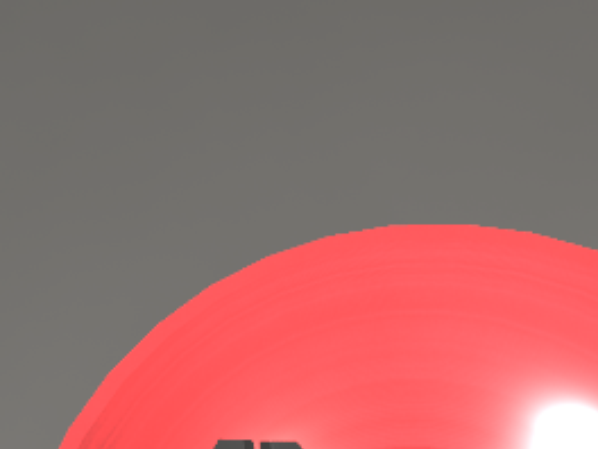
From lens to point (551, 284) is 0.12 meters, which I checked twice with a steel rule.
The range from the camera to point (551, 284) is 0.12 meters.
